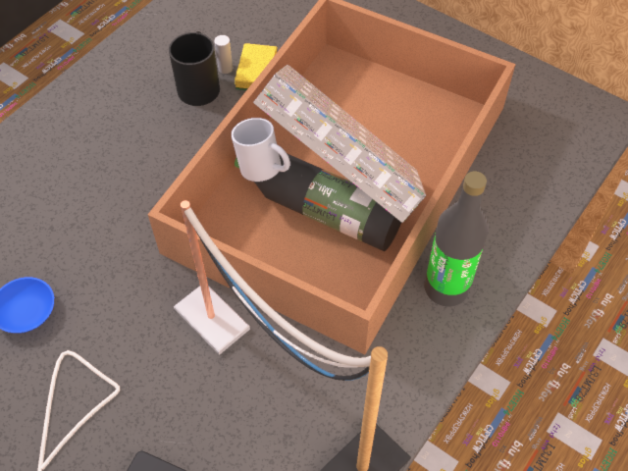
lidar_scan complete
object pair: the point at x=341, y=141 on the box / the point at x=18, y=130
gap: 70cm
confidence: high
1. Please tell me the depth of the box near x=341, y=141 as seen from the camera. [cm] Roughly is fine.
125
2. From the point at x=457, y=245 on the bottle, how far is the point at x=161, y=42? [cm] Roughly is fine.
84
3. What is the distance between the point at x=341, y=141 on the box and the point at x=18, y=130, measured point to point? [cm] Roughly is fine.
70
